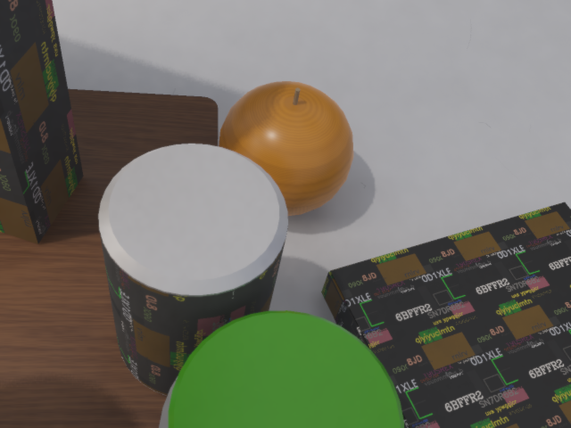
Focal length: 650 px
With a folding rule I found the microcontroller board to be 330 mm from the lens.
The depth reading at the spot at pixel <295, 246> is 385 mm.
